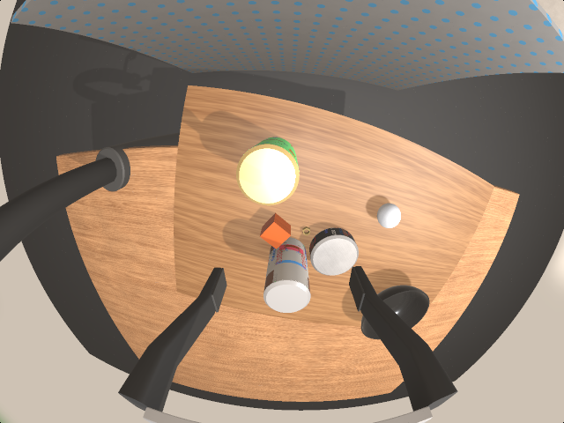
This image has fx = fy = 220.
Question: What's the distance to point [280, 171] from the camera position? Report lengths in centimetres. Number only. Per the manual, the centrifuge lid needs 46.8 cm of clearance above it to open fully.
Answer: 21.7

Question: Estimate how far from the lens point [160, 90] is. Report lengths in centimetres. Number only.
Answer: 107.9

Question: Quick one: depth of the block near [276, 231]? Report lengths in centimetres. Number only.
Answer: 34.2

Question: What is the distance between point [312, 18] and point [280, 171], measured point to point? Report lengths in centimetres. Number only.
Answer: 50.5

